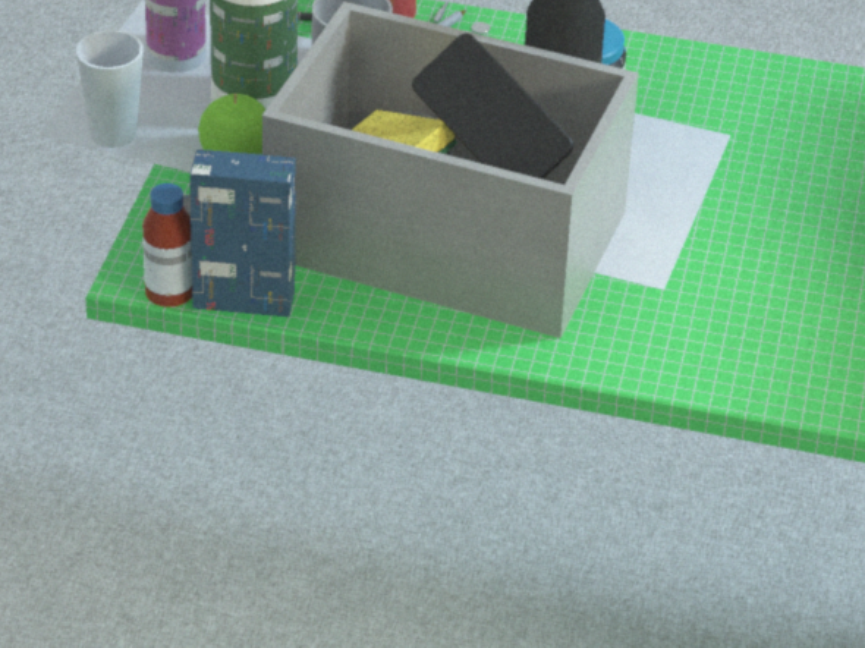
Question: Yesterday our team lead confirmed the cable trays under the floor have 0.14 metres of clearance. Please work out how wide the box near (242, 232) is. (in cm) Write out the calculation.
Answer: Distance ≈ 247.9 cm
Endpoints: (192, 232), (294, 233)
Apparent size = √((294 - 192)² + (233 - 232)²) = 102 px
Focal length ≈ 2720 px
Actual size = distance · apparent size / focal length = 247.9 · 102 / 2720 = 9.3 cm
